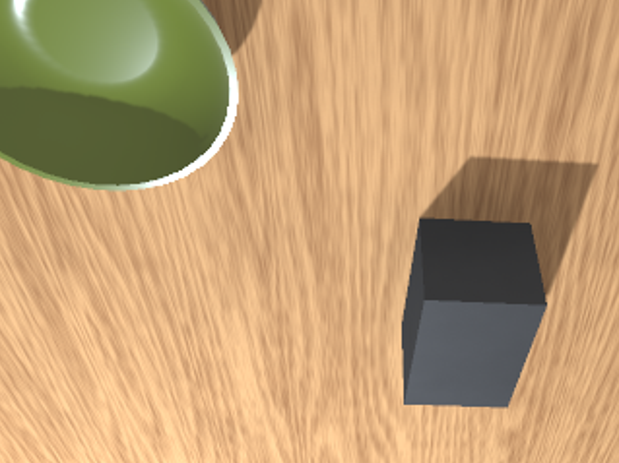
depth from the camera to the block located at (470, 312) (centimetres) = 34
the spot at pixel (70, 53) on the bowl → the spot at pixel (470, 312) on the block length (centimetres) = 20
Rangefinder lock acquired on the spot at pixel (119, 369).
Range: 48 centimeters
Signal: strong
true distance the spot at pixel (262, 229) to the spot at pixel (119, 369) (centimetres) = 15.9
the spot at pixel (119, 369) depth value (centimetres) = 48
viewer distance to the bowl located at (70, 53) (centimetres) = 31
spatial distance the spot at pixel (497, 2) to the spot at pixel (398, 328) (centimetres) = 21
